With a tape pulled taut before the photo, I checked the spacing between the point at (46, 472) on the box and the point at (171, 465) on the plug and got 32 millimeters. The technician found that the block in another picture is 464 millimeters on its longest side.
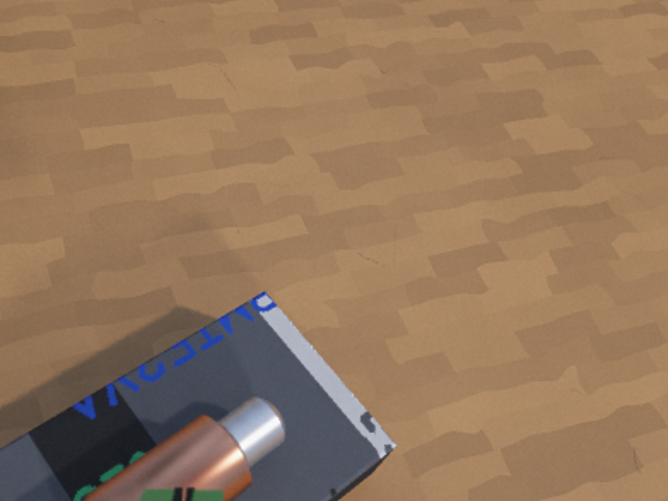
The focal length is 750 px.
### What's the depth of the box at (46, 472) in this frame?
156 millimeters

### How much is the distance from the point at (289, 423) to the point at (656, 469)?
113 millimeters

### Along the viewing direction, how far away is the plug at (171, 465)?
146 millimeters

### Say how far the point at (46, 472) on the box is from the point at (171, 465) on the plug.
32 millimeters

